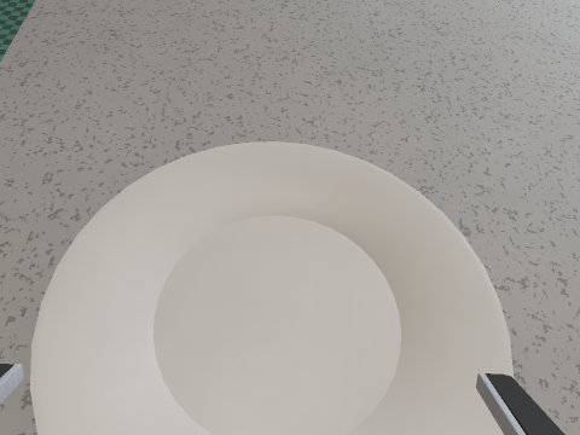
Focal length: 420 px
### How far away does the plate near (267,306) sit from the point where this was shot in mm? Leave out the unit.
170

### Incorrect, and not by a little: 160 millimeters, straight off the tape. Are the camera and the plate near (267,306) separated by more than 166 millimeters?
No

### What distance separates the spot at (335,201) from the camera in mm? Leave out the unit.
187

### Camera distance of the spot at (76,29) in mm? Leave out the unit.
264

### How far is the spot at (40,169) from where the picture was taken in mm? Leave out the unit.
195

